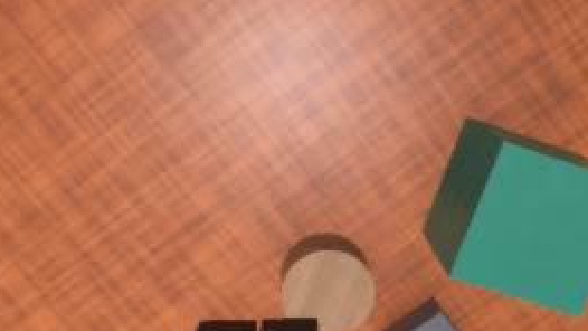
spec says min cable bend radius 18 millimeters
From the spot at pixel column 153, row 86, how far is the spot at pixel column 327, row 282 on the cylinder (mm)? 101 millimeters
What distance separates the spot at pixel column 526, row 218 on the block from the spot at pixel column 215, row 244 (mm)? 123 millimeters
